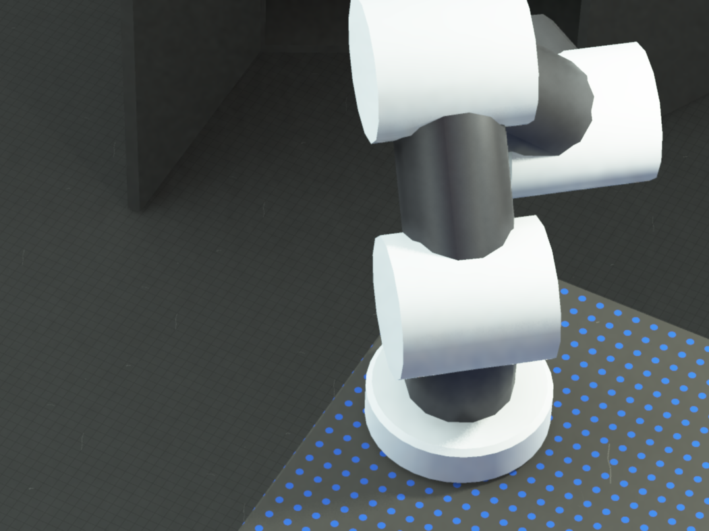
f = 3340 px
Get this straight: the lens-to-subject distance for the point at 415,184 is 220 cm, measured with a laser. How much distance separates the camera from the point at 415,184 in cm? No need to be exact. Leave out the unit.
220
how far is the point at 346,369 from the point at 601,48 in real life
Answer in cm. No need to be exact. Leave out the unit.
105
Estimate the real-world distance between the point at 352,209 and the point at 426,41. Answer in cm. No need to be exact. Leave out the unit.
133
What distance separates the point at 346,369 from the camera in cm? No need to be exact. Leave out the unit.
334
